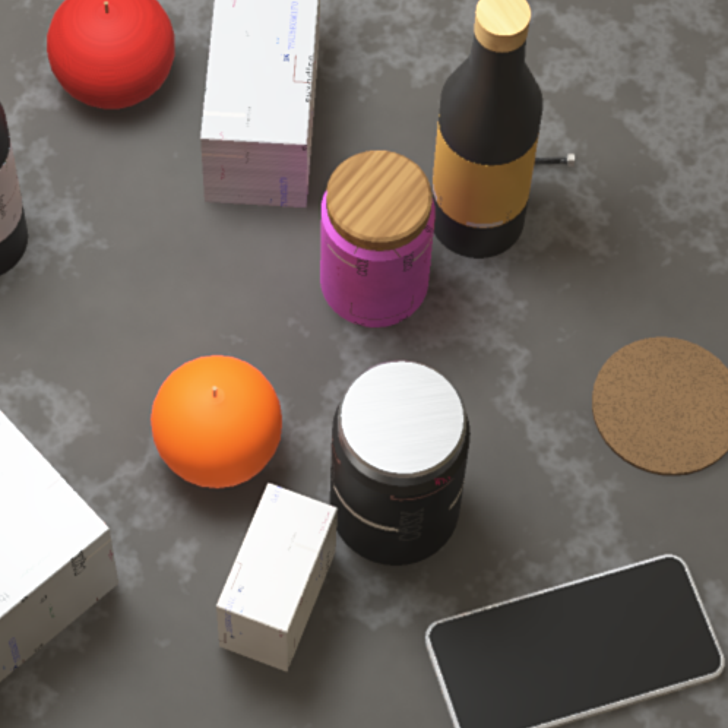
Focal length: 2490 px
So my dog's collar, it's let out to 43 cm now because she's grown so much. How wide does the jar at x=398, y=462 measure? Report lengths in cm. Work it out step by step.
Distance from the camera: about 136.7 cm
Edges: (330, 459), (465, 465)
Size in the image = sqrt((465 - 330)^2 + (465 - 459)^2) = 135 px
Physical size = distance from the camera * size in the image / focal length = 136.7 * 135 / 2490 = 7.4 cm
